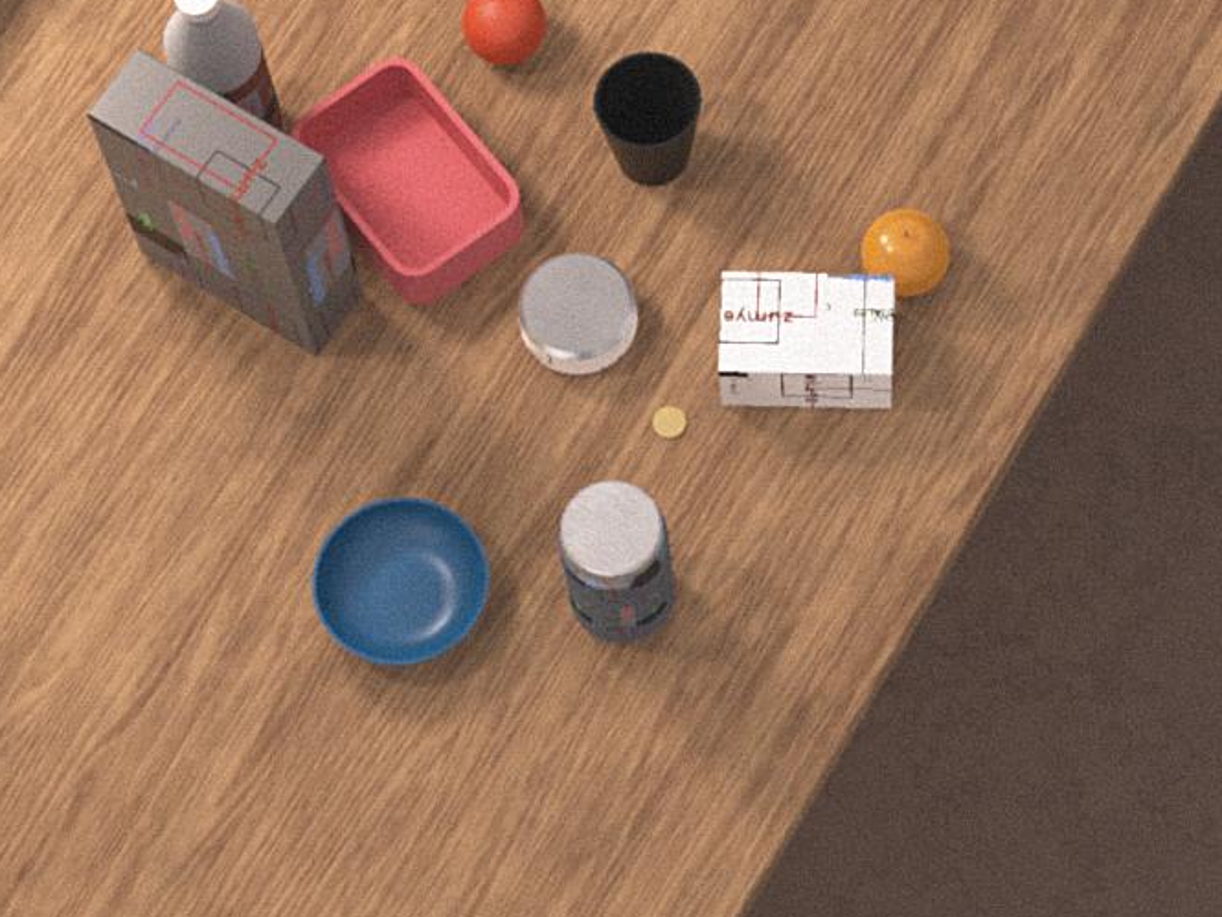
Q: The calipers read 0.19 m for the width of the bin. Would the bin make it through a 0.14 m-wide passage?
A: Nope.
